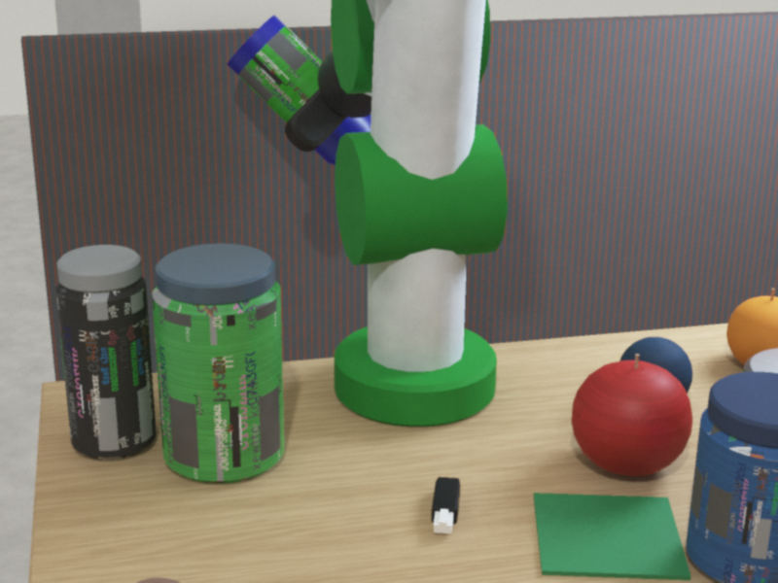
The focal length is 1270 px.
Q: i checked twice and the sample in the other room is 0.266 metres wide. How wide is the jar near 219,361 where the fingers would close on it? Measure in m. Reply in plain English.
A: Just about 0.083 metres.
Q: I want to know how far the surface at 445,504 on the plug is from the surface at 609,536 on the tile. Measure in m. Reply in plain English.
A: Close to 0.106 metres.
